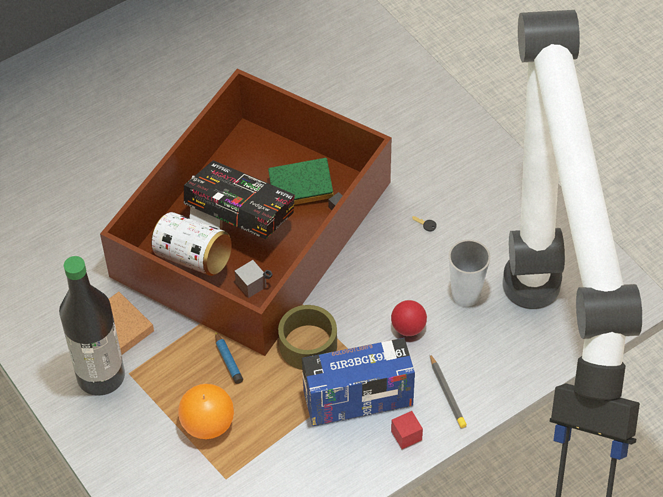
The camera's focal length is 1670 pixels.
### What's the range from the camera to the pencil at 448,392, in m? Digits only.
2.57

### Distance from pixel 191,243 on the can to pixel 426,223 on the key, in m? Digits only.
0.41

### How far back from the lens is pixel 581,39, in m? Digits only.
4.01

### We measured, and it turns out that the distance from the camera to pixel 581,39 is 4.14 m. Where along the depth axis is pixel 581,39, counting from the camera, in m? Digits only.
4.14

